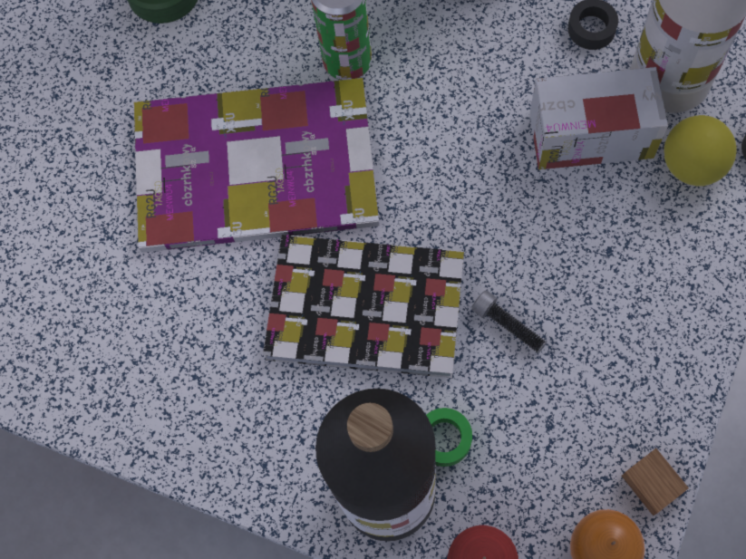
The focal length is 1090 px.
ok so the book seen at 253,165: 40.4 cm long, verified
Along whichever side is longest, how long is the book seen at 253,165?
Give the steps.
Actual size ≈ 40.4 cm (from the question)
There's nothing to calculate: the length is 40.4 cm.
